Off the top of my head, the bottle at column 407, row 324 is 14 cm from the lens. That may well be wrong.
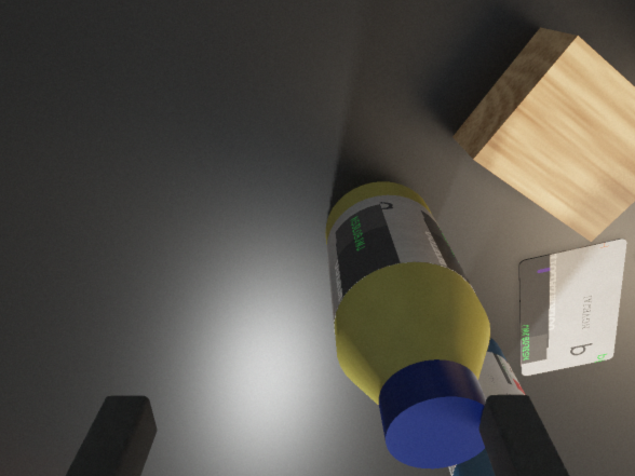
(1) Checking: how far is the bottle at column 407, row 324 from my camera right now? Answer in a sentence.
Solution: The camera sees the bottle at column 407, row 324 at a depth of 13 cm.
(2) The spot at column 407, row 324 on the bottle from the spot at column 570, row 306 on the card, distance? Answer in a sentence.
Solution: A straight line from the spot at column 407, row 324 on the bottle to the spot at column 570, row 306 on the card would be 16 cm long.
